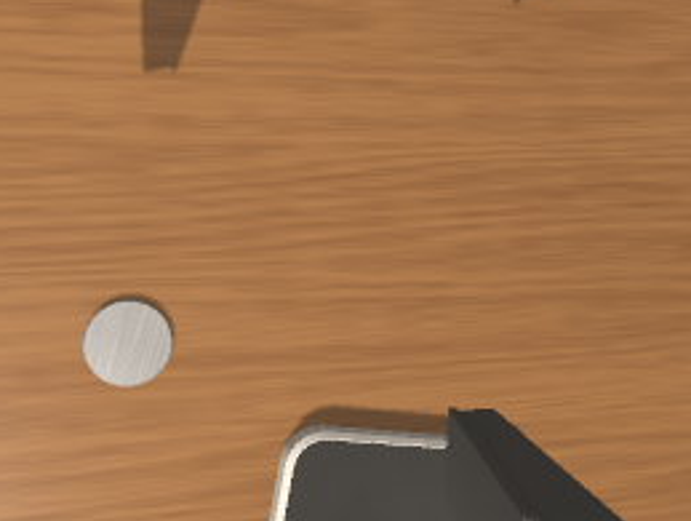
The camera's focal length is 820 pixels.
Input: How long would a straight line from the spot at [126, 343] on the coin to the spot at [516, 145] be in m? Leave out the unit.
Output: 0.124
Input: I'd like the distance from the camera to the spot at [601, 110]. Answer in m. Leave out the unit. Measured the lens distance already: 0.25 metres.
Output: 0.25
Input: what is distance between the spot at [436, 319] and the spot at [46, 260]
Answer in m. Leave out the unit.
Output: 0.111
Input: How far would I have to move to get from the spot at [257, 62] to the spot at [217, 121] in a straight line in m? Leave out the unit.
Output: 0.018
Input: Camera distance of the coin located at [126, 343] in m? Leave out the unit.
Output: 0.208
